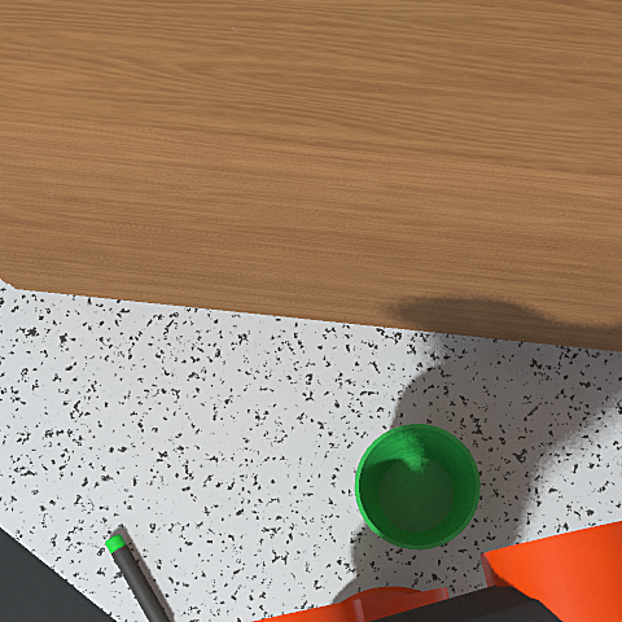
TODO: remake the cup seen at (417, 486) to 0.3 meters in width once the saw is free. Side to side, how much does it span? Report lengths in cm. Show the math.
Distance from the camera ≈ 117.8 cm
Endpoints: (355, 486), (480, 486)
Size in the image = 480 - 355 = 125 px
Focal length ≈ 1690 px
Real size = distance from the camera · size in the image / focal length = 117.8 · 125 / 1690 = 8.7 cm
